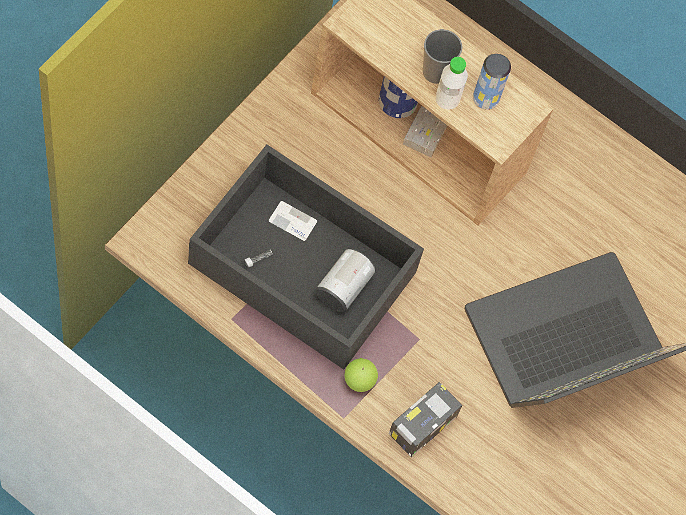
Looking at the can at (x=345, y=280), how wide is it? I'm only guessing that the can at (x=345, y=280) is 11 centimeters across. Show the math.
Depth ≈ 383.6 cm
Opposite edges: (331, 269), (360, 291)
Apparent span = √((360 - 331)² + (291 - 269)²) = 36 px
Focal length ≈ 1940 px
Real span = depth · apparent span / focal length = 383.6 · 36 / 1940 = 7.1 cm
